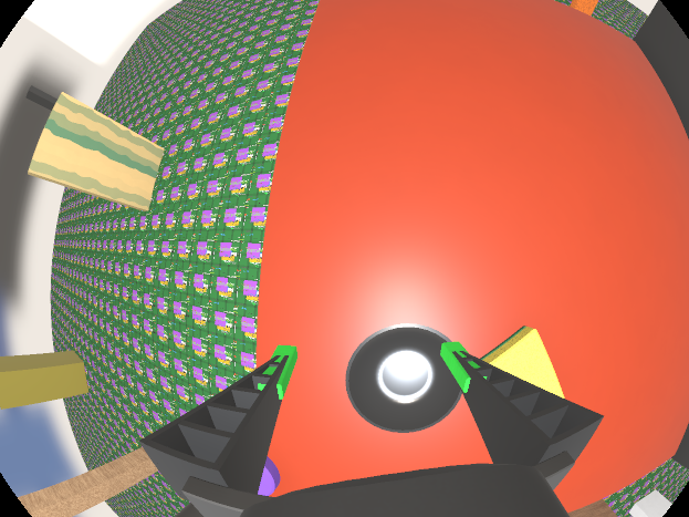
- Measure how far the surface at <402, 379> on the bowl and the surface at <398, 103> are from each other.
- 30 cm
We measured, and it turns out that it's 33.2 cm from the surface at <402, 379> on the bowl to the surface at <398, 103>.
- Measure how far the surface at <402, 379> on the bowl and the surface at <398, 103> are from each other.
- 33.2 cm
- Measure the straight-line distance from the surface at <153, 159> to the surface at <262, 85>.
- 89.6 cm
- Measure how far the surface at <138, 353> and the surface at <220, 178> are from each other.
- 131.4 cm
